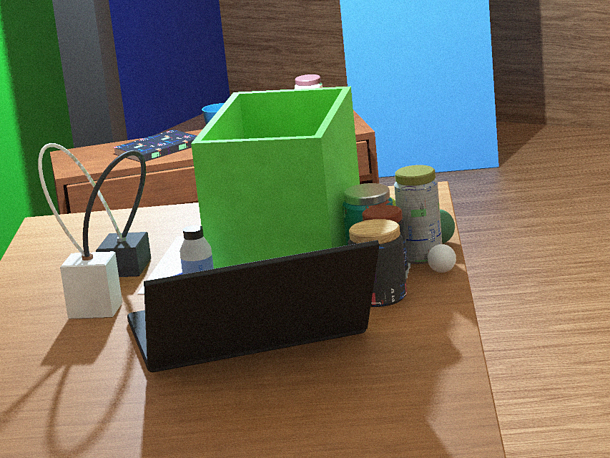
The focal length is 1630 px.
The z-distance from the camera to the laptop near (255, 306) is 216cm.
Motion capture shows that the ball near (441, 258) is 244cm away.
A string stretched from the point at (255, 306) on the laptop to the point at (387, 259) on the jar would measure 26cm.
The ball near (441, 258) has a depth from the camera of 244cm.
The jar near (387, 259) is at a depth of 233cm.
